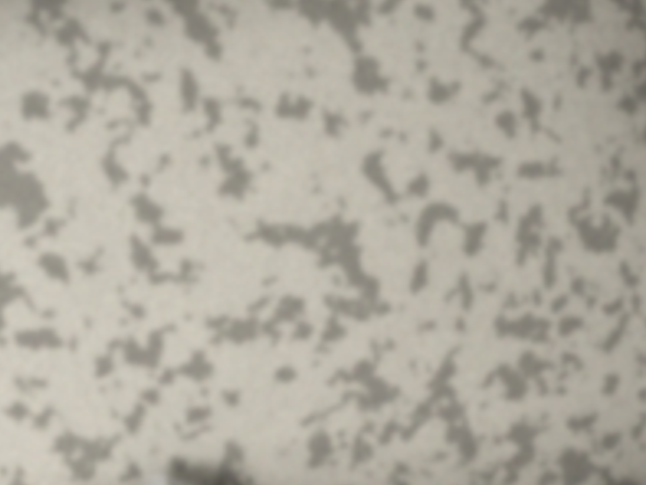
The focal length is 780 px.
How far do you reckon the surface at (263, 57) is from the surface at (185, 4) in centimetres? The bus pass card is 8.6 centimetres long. 1.3
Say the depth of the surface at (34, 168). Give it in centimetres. 9.9
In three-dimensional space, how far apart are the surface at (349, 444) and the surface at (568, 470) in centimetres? 4.7
